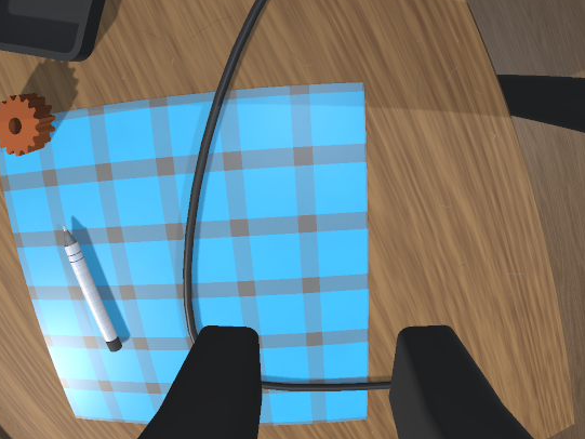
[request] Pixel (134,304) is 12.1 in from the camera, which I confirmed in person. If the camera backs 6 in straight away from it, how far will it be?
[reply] 18.1 in
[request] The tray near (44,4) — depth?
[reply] 9.4 in
